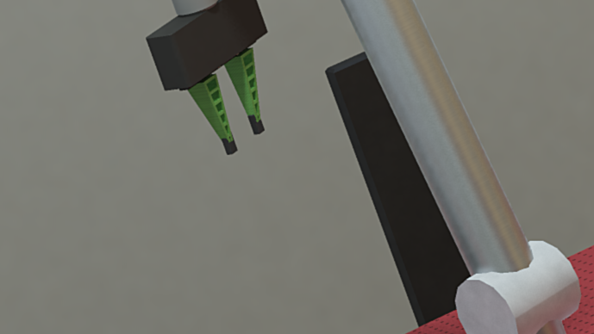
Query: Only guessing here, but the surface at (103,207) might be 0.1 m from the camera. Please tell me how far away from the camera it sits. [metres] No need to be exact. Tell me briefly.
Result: The depth is 6 m.
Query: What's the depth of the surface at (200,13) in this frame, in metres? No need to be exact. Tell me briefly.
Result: It's about 3.7 m away.
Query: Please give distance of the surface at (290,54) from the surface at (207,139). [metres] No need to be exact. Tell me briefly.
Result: Estimated: 0.2 m.
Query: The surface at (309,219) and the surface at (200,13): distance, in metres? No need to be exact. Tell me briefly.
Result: About 2.2 m apart.
